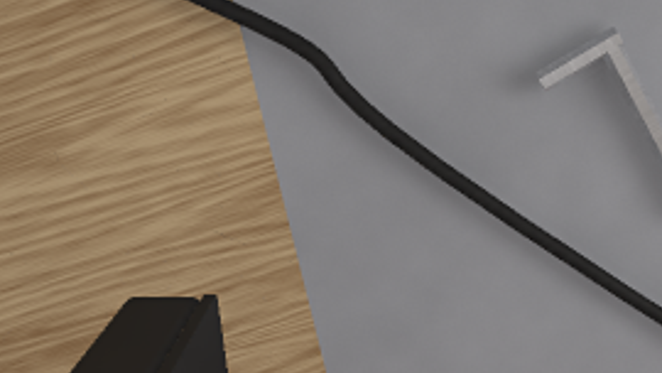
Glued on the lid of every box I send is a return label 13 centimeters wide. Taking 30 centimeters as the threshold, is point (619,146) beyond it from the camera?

no

